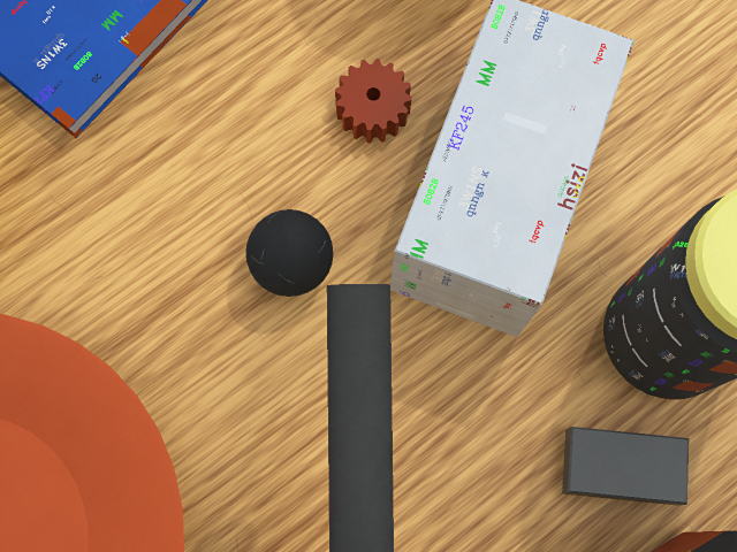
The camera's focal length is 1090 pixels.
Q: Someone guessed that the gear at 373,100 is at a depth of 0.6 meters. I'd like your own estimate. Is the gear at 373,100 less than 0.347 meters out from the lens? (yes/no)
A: no
